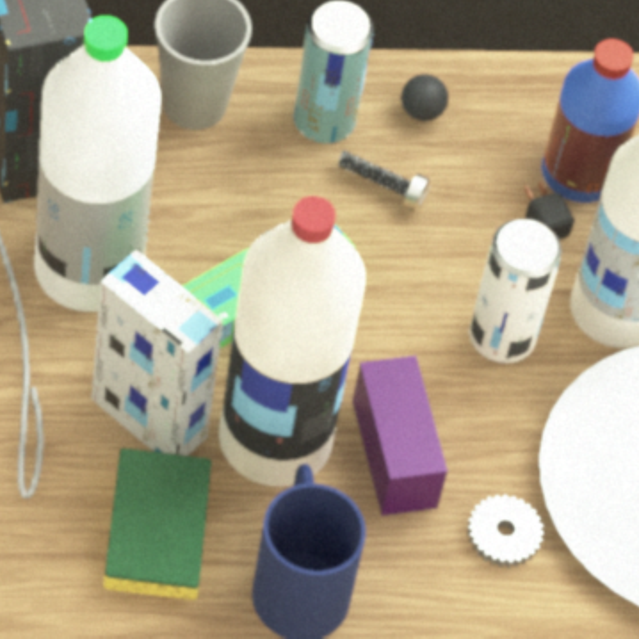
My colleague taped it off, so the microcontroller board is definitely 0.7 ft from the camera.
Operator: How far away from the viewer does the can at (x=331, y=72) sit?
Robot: 8.2 ft
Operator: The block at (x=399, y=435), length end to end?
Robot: 0.4 ft
